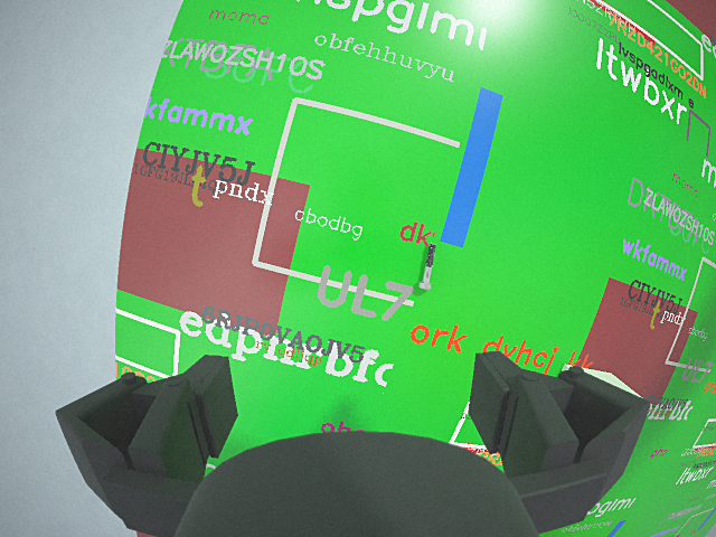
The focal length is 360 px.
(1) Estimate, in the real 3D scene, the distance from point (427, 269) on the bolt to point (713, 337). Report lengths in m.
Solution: 0.295m
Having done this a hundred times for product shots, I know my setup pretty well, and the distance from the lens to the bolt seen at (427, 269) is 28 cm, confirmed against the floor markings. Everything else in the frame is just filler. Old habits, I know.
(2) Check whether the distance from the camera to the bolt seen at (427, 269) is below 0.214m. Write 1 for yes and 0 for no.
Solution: 0
